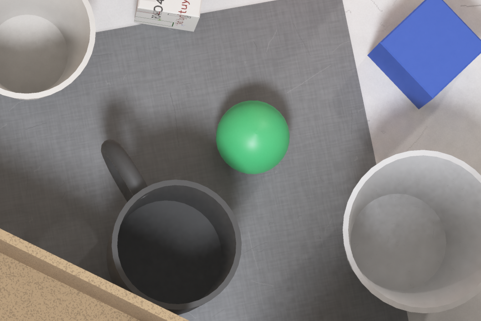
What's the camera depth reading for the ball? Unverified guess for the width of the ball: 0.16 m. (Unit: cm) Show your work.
Actual size ≈ 4.2 cm
Endpoints: (216, 137), (289, 137)
Size in the image = 289 - 216 = 73 px
Focal length ≈ 1920 px
Distance from the camera = focal length · actual size / size in the image = 1920 · 4.2 / 73 = 110.5 cm
